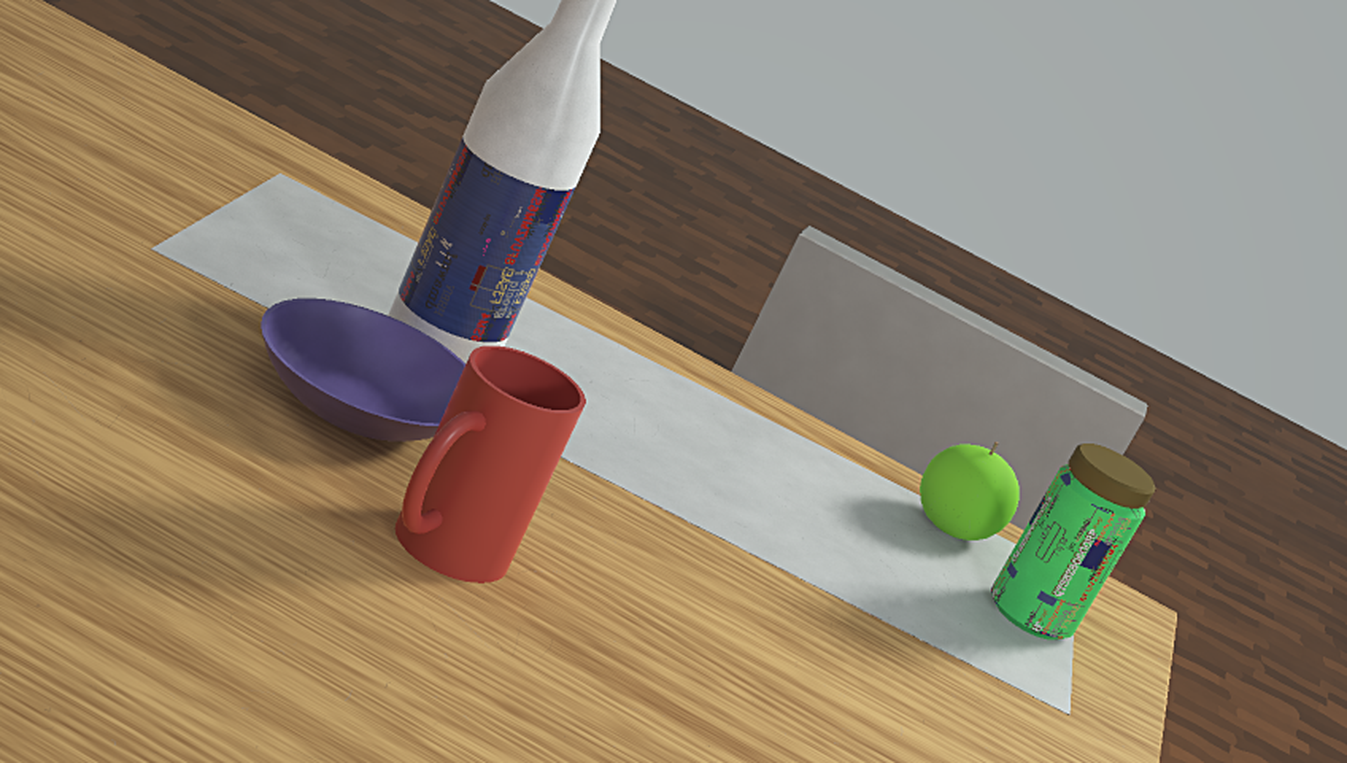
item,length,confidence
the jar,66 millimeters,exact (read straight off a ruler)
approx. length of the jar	66 millimeters
